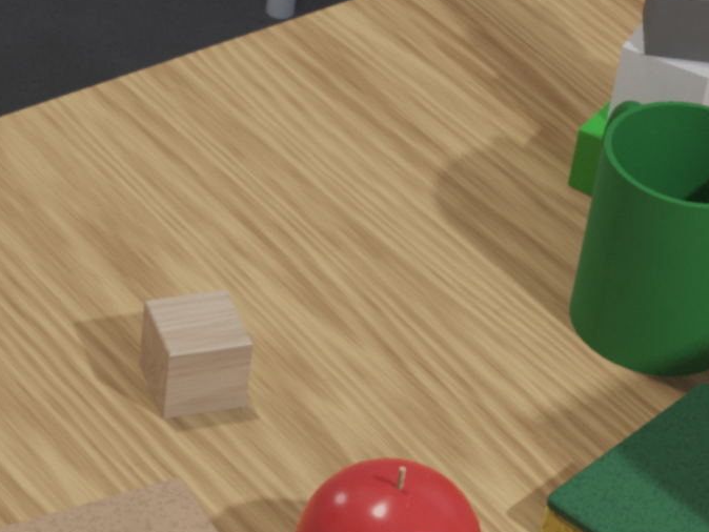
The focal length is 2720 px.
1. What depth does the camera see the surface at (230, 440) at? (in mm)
1179 millimetres.
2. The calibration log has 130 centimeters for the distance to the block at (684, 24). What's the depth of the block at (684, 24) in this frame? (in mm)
1300 millimetres.
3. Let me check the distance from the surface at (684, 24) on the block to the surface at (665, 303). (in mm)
152 millimetres.
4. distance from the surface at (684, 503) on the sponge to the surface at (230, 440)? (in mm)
198 millimetres.
